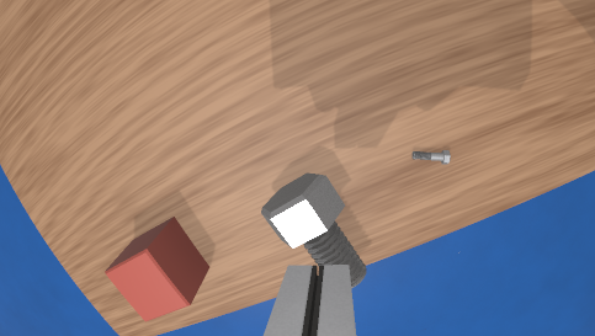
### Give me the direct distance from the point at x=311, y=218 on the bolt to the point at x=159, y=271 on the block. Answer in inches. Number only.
3.1

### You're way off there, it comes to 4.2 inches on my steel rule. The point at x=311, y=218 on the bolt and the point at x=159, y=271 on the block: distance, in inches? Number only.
4.2

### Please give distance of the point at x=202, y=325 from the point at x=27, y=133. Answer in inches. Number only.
9.3

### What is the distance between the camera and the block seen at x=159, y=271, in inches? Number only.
8.2

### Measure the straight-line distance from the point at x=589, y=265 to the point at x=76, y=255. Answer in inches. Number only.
18.9

